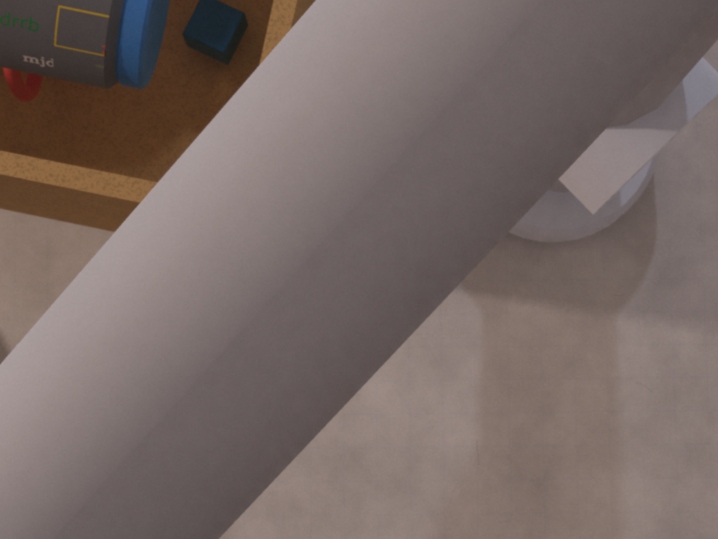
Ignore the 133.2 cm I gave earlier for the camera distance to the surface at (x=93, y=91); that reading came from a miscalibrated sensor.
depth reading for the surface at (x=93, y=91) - 98.5 cm
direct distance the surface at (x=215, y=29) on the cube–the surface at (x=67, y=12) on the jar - 17.9 cm
